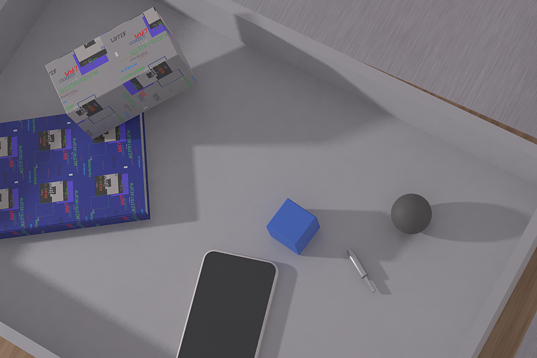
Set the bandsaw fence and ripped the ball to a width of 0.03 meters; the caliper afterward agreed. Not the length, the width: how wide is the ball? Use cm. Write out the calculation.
Actual size = 3.0 cm (given)
Answer: 3.0 cm
